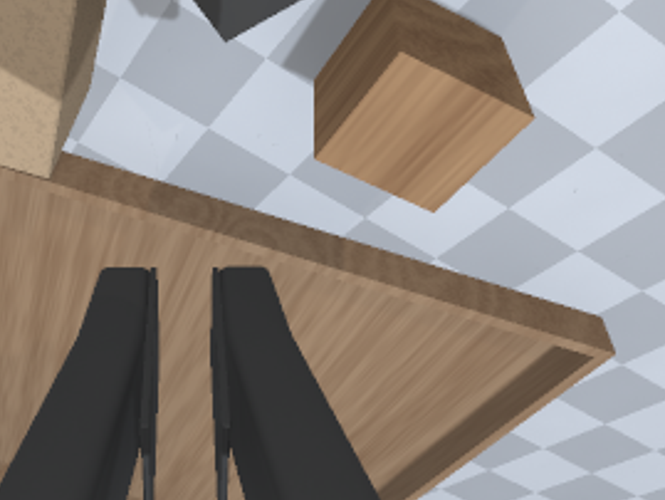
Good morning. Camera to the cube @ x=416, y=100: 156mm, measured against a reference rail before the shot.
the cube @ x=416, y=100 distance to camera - 156mm
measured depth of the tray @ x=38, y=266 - 251mm
